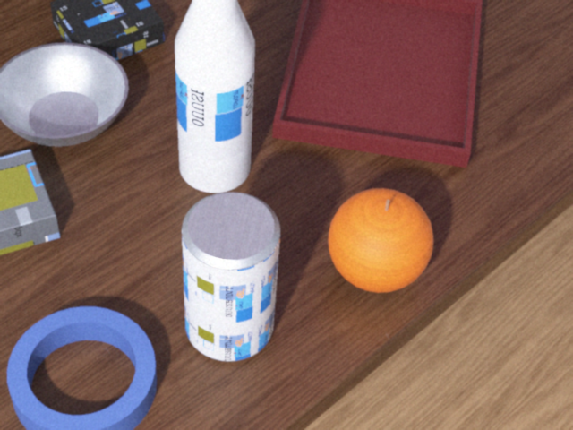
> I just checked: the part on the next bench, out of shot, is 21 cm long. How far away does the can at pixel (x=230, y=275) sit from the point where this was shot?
About 72.3 cm
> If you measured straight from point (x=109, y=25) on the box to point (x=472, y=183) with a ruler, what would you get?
About 35.4 cm
